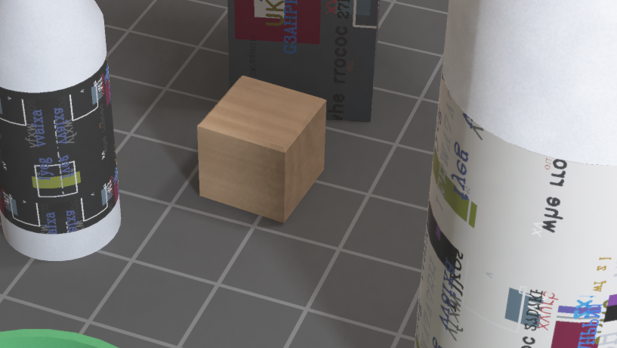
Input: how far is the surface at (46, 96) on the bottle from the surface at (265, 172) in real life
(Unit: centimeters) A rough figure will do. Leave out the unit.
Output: 10
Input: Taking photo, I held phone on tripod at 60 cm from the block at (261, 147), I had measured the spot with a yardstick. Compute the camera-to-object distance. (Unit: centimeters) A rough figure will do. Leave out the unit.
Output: 60
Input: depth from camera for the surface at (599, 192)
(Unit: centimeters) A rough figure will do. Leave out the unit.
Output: 41
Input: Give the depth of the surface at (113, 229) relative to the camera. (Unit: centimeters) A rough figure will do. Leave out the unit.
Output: 61
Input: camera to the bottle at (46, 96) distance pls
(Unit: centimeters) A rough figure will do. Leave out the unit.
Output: 55
